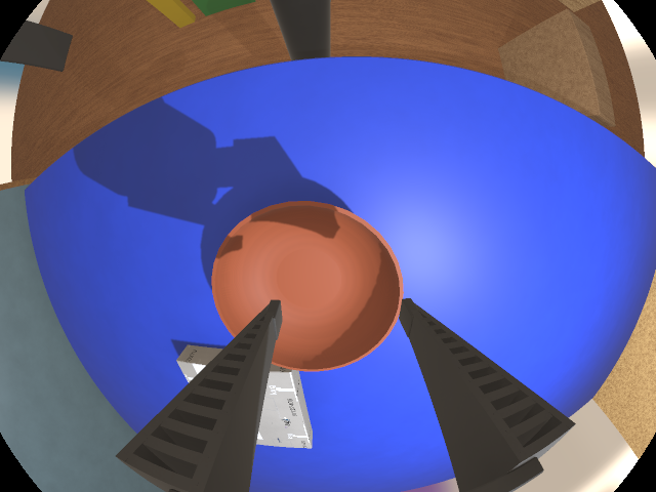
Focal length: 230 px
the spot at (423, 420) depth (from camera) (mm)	292
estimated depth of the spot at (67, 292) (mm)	234
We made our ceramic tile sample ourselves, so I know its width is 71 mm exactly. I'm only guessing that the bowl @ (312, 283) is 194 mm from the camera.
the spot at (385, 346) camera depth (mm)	239
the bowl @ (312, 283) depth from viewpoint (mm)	212
